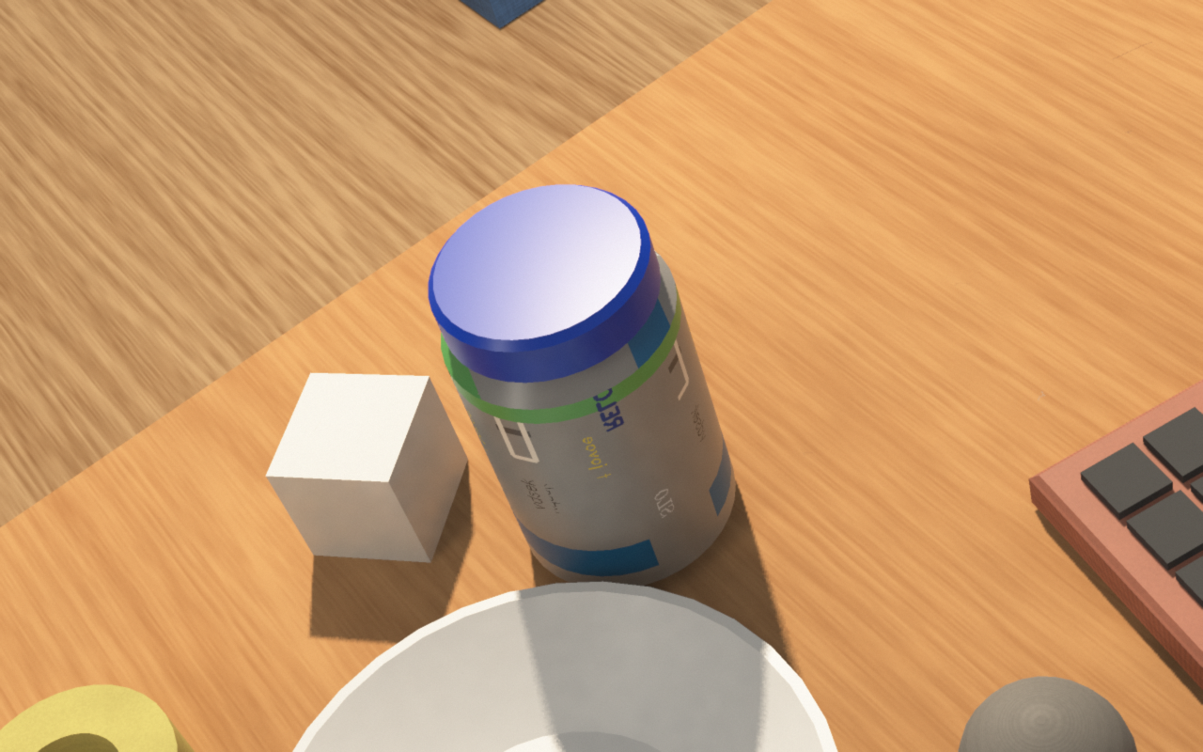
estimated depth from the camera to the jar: 17.8 in
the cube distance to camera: 20.3 in
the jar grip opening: 2.3 in
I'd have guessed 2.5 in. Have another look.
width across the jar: 2.3 in
